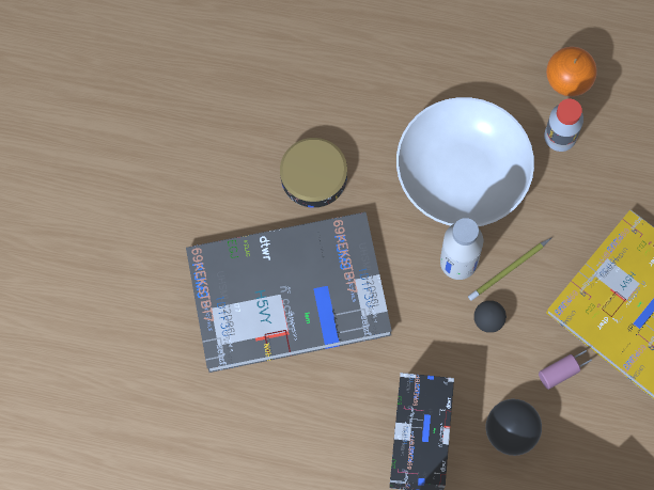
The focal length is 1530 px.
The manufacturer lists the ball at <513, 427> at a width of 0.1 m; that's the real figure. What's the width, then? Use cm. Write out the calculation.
Actual size = 10.0 cm (given)
So the width is 10.0 cm.
